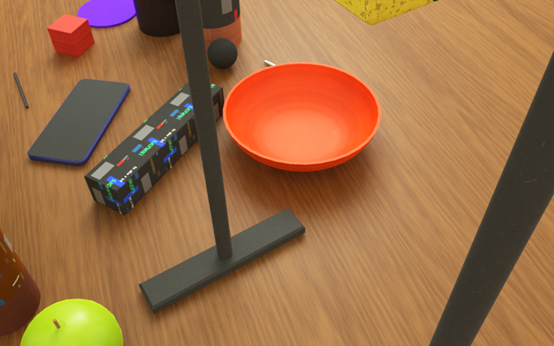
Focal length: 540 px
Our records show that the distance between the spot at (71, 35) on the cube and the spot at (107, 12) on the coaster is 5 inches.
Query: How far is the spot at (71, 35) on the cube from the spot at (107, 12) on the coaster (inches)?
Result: 5
